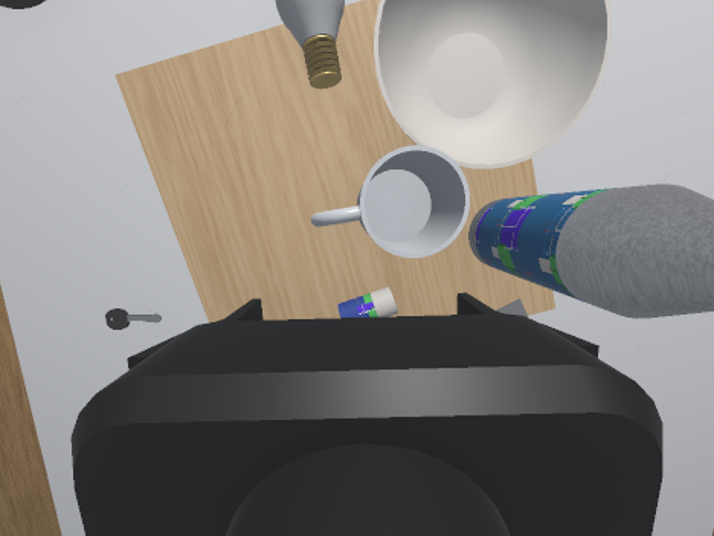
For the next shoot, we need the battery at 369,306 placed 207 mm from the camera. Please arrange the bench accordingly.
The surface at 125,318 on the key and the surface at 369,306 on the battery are 232 mm apart.
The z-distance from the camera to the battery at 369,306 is 259 mm.
